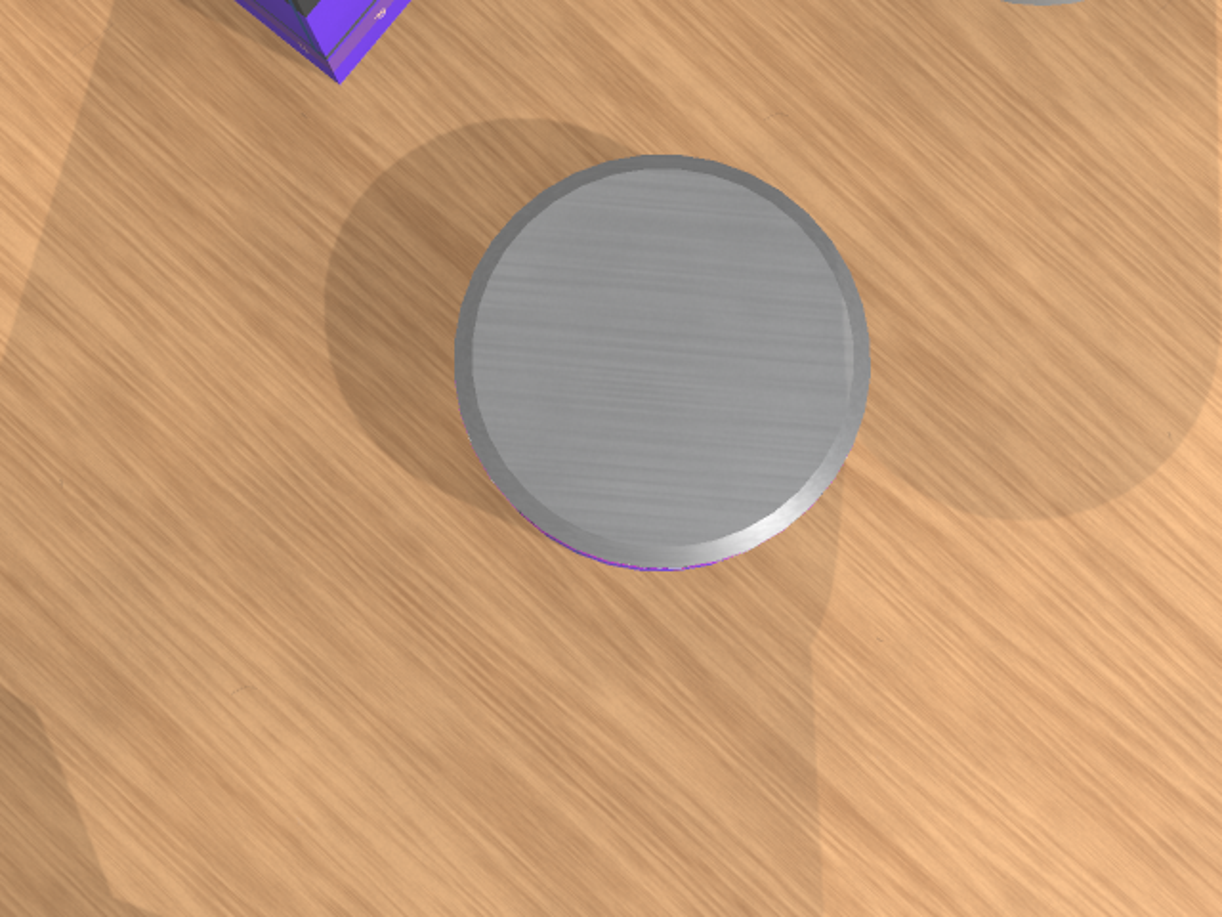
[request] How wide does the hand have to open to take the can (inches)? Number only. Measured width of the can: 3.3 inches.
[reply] 3.3
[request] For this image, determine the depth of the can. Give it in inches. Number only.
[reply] 14.4
